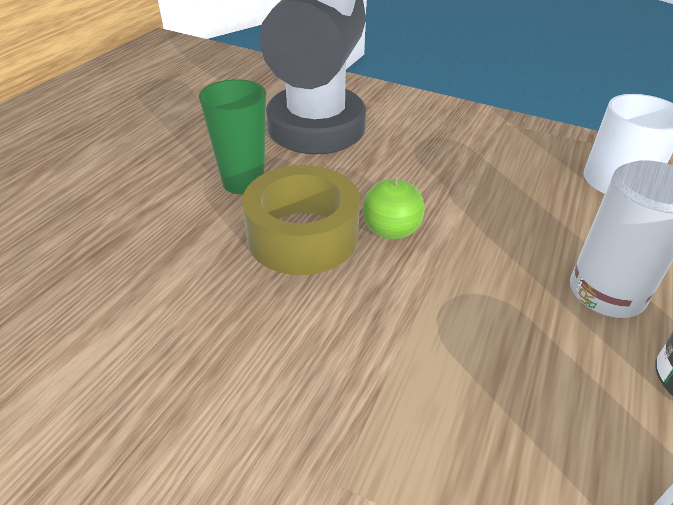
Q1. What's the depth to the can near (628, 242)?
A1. about 0.426 metres

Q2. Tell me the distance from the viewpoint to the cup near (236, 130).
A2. about 0.546 metres

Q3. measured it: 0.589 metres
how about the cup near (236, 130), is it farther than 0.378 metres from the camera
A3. yes

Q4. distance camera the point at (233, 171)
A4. about 0.63 metres

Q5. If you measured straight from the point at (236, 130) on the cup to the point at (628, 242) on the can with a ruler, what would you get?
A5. about 0.39 metres

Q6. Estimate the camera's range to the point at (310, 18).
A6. about 0.612 metres

